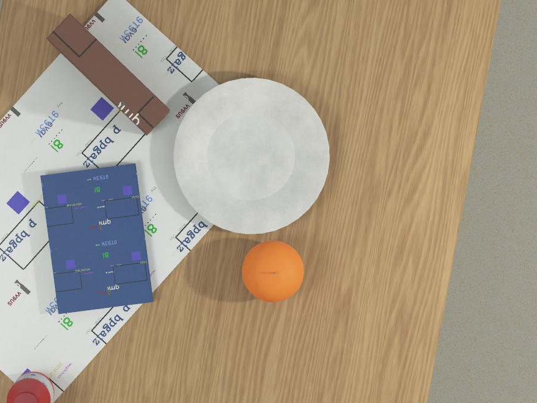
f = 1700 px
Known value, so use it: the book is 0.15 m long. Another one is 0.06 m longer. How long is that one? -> 0.21 m
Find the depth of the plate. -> 1.83 m
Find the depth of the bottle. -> 1.74 m
